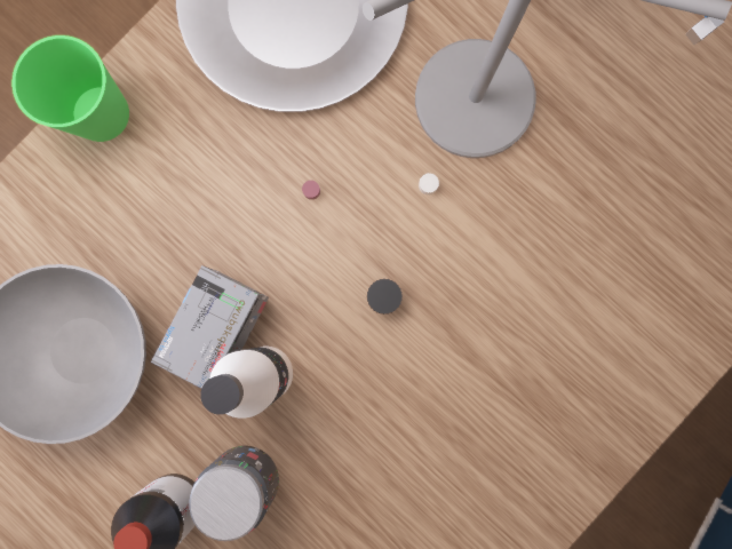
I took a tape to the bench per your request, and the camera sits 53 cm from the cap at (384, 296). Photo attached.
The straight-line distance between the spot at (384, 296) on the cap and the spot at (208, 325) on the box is 13.2 cm.
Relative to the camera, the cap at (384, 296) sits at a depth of 53 cm.
